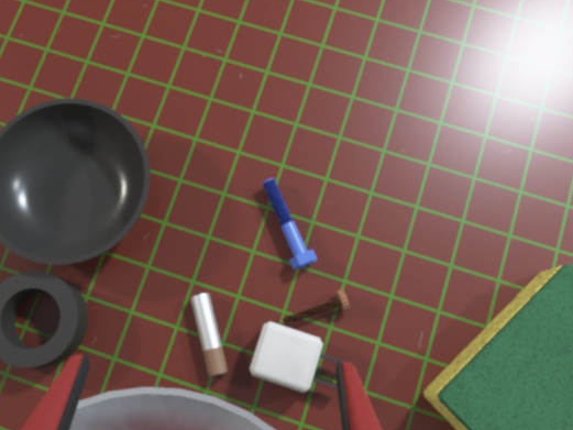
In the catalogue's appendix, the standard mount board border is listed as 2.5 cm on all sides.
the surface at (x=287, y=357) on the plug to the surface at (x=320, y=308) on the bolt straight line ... 3.5 cm
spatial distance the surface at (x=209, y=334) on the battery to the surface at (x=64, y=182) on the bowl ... 12.3 cm
